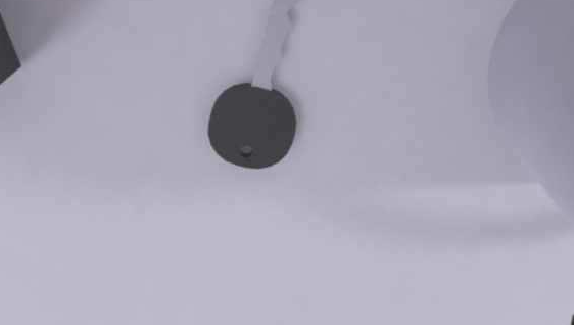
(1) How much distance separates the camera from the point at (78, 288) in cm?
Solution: Approx. 23.4 centimetres
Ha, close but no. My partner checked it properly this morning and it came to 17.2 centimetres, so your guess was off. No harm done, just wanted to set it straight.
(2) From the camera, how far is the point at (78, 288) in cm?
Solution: 17.2 centimetres
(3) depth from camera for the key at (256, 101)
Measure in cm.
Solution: Approx. 15 centimetres
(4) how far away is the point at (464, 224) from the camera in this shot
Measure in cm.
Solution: Approx. 16.6 centimetres
